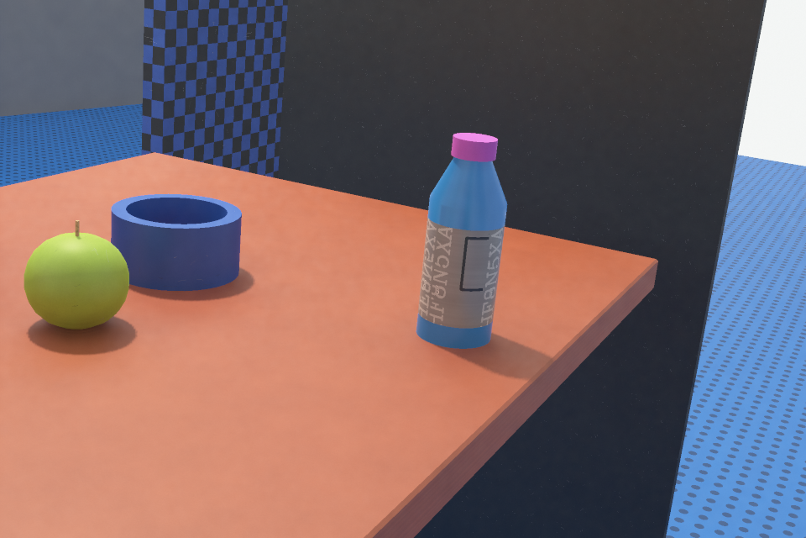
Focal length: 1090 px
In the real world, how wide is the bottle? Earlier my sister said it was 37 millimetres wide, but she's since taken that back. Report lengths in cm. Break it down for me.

Distance ≈ 73.1 cm
Edge pixels: (426, 236), (501, 244)
Apparent size = sqrt((501 - 426)^2 + (244 - 236)^2) = 75 px
Actual size = distance * apparent size / focal length = 73.1 * 75 / 1090 = 5.0 cm
